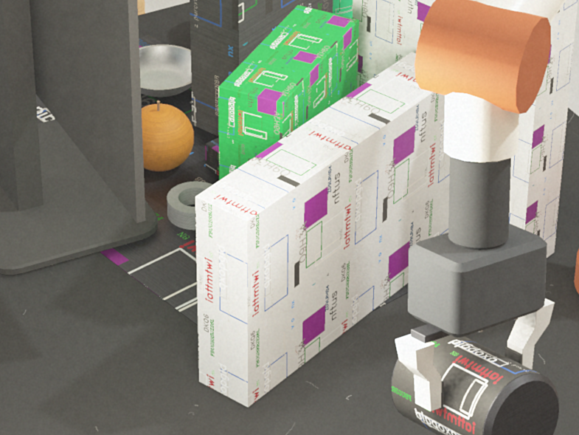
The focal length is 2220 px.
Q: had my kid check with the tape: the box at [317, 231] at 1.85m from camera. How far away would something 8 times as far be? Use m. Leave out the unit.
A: 14.8
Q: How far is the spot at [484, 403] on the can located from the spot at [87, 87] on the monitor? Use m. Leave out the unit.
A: 0.5
